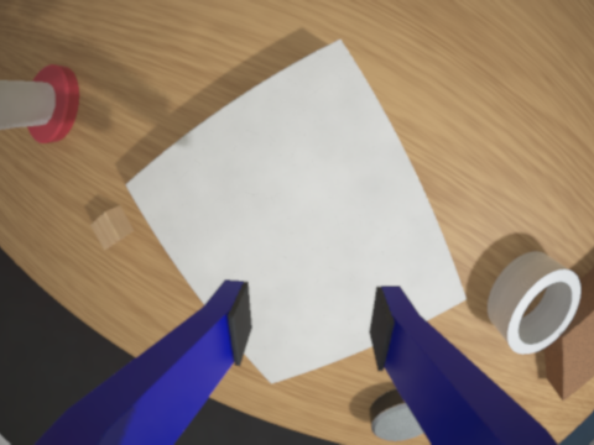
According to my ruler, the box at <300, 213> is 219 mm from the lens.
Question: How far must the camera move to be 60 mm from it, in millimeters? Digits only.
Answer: 159

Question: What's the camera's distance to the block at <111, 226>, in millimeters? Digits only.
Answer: 245

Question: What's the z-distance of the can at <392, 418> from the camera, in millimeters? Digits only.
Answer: 277

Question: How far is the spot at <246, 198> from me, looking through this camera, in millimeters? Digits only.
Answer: 219

